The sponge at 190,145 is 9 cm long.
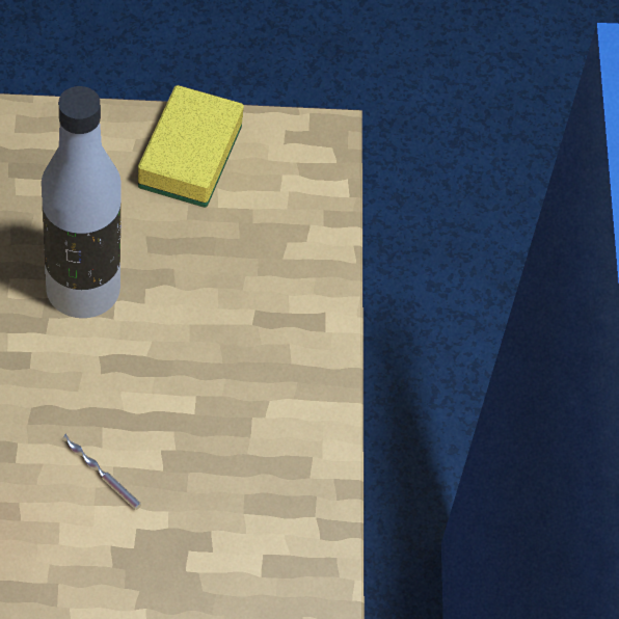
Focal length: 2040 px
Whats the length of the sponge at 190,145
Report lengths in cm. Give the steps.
Actual span = 9.0 cm (from the question)
Answer: 9.0 cm
